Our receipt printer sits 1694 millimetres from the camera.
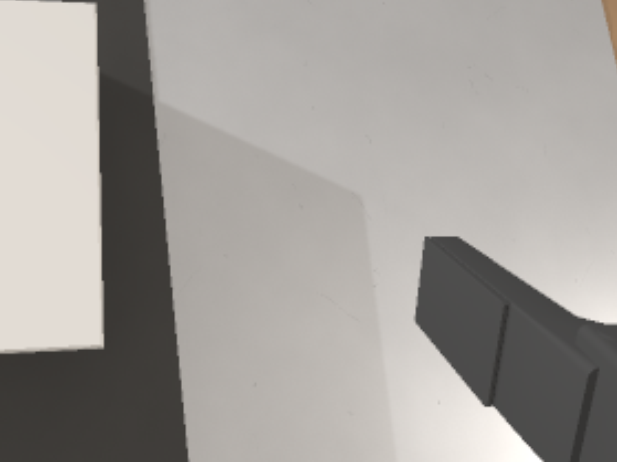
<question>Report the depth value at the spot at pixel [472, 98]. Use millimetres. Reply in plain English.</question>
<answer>Close to 295 millimetres.</answer>
